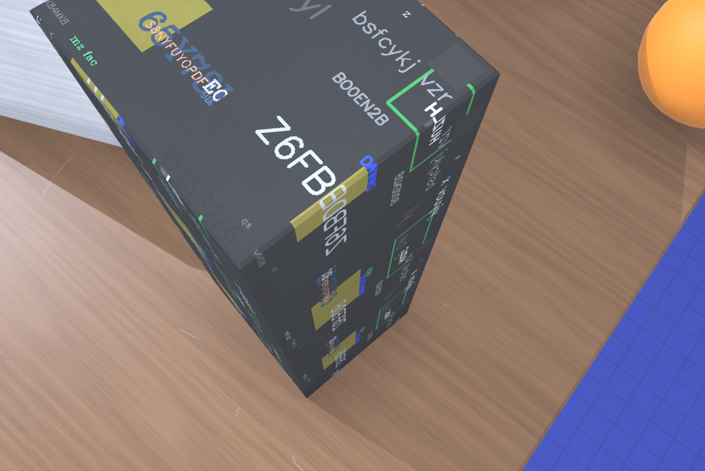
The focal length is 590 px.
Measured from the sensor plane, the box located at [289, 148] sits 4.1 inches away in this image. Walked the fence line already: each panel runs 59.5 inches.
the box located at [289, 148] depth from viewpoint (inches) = 4.1
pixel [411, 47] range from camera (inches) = 4.4
